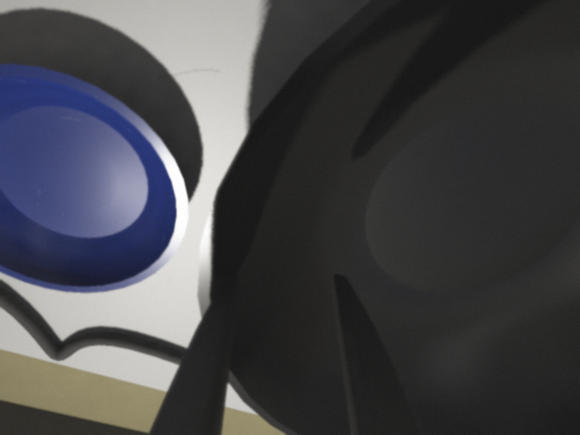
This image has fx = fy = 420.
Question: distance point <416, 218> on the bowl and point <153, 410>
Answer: ~53 inches

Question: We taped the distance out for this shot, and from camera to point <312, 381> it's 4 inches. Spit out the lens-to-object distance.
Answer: 4 inches

